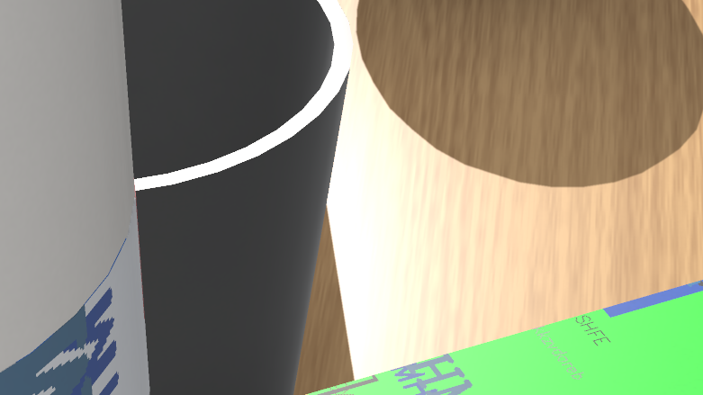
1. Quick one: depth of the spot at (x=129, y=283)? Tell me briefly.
Along the camera's viewing axis, the spot at (x=129, y=283) is 254 millimetres out.
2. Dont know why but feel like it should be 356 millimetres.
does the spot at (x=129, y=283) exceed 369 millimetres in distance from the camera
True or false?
false
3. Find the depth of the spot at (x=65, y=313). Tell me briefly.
The spot at (x=65, y=313) is at a depth of 240 millimetres.
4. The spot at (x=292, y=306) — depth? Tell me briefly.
The spot at (x=292, y=306) sits 427 millimetres from the camera.
